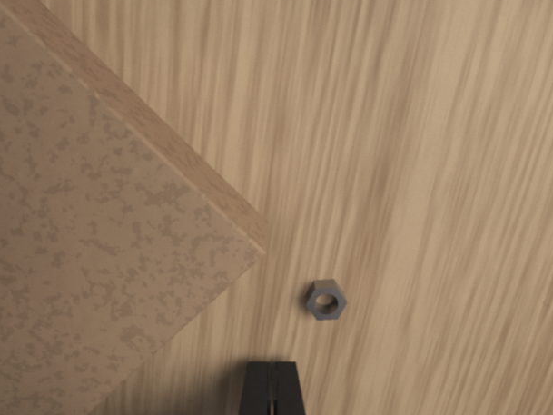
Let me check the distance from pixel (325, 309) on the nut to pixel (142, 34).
11 cm
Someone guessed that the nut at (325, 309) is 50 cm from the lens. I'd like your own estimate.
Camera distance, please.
It's roughly 15 cm from the lens.
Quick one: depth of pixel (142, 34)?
It's about 12 cm away.
